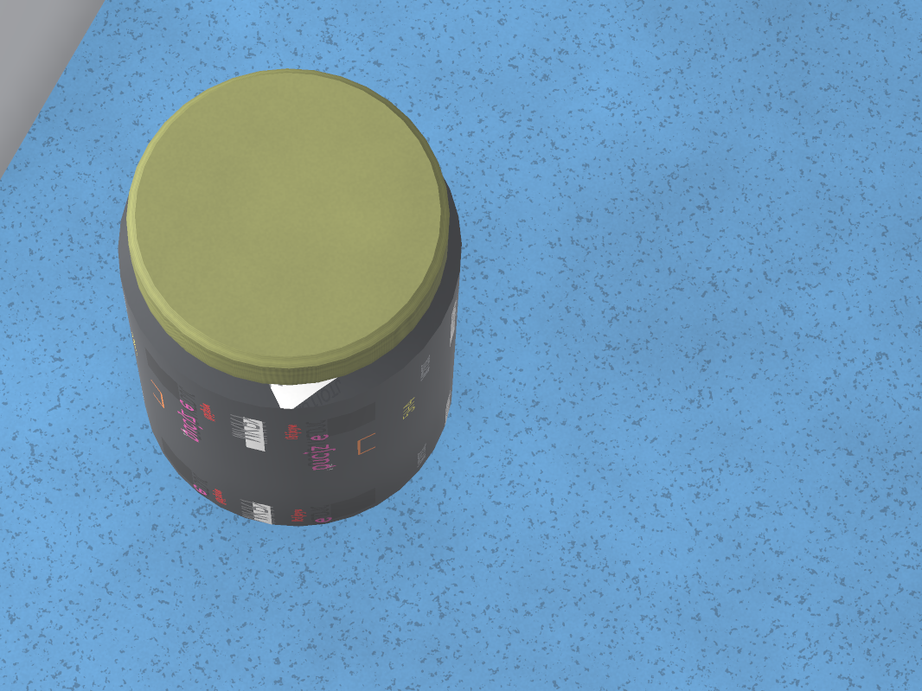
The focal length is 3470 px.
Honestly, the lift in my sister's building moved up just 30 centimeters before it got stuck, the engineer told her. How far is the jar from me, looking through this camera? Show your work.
Physical size: about 7.5 cm
Endpoints: (122, 286), (457, 308)
Size in pixels = sqrt((457 - 122)^2 + (308 - 286)^2) = 336 px
Distance from the camera = focal length * physical size / size in pixels = 3470 * 7.5 / 336 = 77.5 cm
